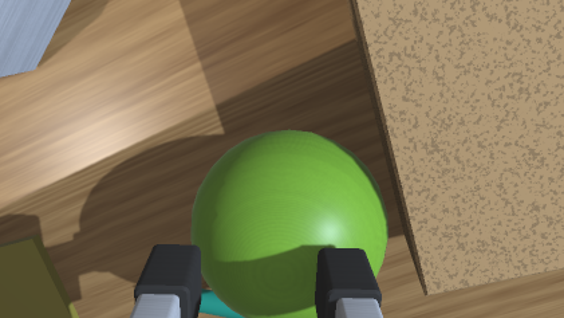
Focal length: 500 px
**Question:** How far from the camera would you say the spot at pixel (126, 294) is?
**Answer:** 0.172 metres

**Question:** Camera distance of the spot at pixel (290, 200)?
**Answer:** 0.107 metres

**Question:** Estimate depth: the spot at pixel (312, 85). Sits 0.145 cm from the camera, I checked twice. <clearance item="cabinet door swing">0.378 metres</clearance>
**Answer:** Roughly 0.145 metres. The 0.145 cm figure must have the wrong number or unit.

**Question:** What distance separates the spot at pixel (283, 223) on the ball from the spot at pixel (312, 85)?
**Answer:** 0.054 metres

